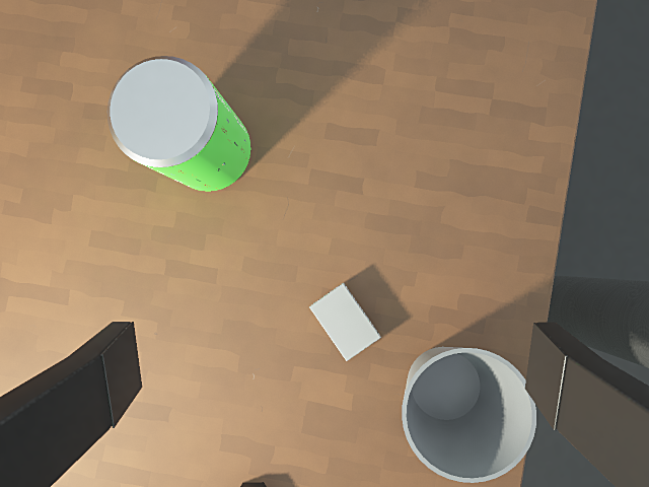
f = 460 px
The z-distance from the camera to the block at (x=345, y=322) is 376 millimeters.
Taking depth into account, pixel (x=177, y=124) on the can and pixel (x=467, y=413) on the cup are 317 millimeters apart.
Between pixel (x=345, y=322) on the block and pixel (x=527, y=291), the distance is 157 millimeters.
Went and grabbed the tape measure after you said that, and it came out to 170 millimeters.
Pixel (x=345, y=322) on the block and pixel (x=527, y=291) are 170 millimeters apart.
